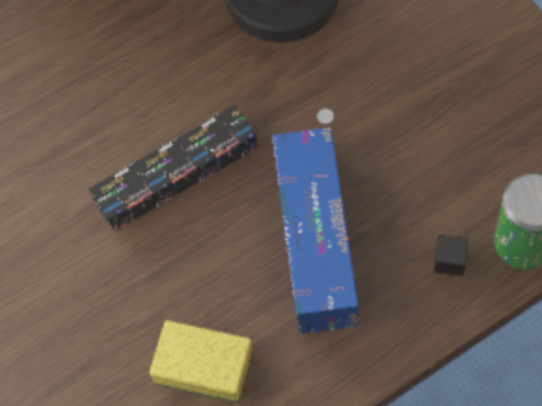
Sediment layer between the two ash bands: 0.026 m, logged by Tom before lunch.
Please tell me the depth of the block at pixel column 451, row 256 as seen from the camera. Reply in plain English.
The depth is 1.61 m.

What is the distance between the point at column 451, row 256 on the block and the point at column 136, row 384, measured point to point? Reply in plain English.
Around 0.37 m.

